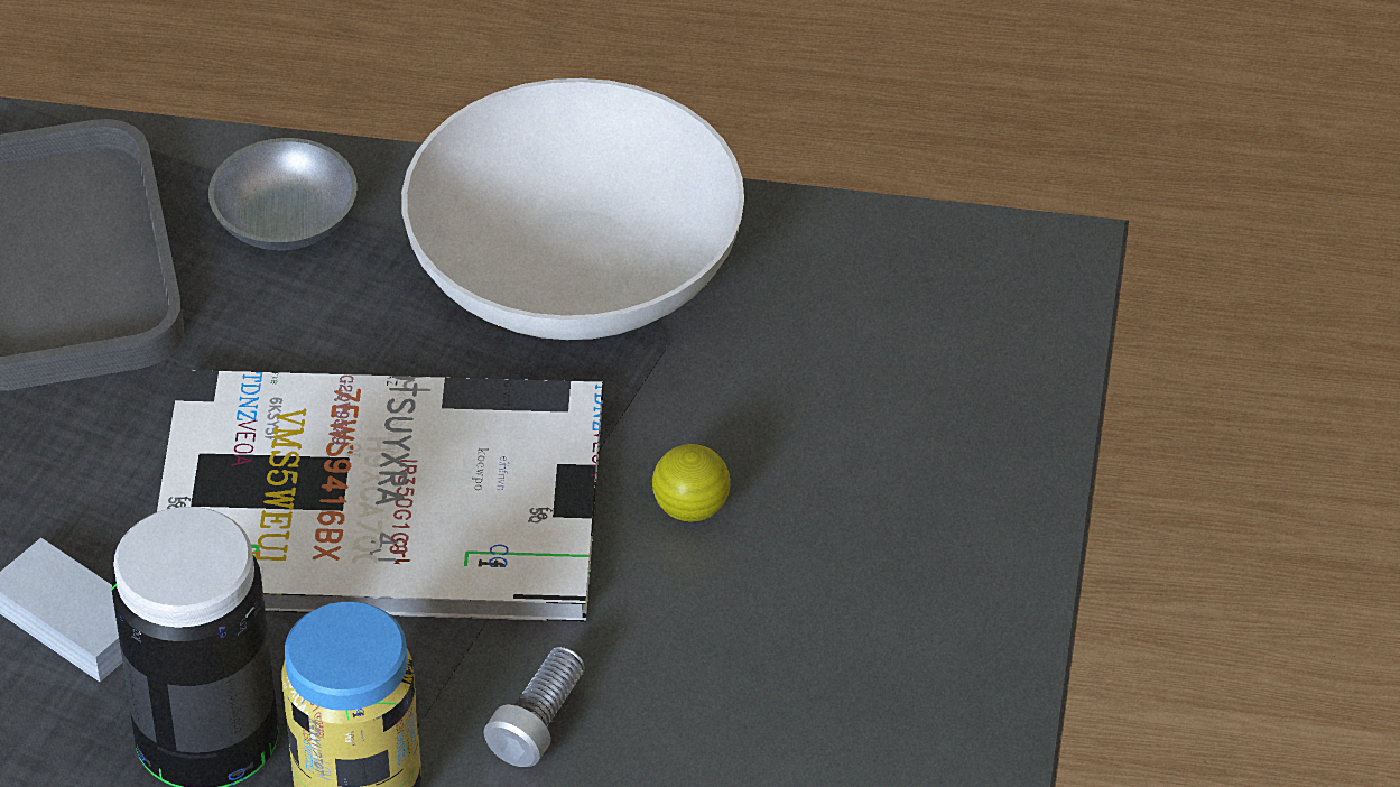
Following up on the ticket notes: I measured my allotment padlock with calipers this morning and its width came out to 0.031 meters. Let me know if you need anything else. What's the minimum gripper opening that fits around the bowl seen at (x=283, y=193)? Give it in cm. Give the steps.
Distance ≈ 239.3 cm
Edge pixels: (209, 193), (355, 193)
Span in the image = 355 - 209 = 146 px
Focal length ≈ 4380 px
Real span = distance × span in the image / focal length = 239.3 × 146 / 4380 = 8.0 cm
